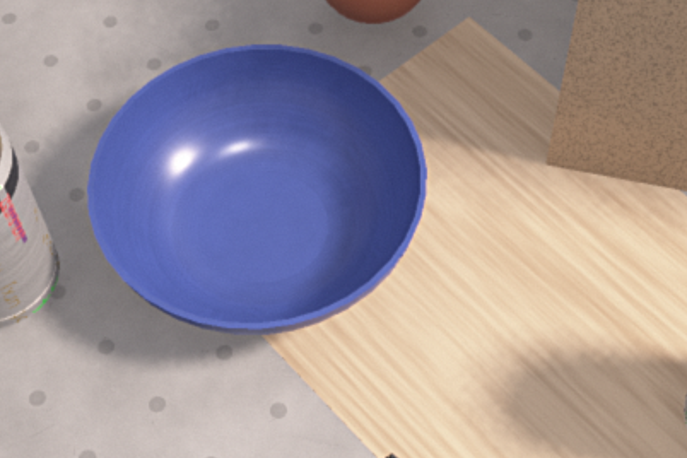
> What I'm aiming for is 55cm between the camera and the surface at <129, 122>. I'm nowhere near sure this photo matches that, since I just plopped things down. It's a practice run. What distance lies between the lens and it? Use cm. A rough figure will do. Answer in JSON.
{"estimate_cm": 66}
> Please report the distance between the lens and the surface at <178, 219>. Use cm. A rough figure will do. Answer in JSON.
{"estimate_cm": 67}
